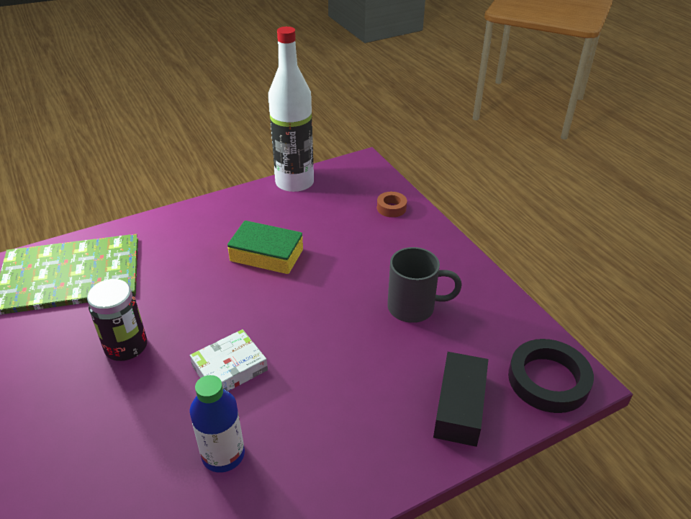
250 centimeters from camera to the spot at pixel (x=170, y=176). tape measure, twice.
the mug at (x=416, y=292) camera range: 95.6 centimeters
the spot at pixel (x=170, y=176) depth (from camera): 250 centimeters
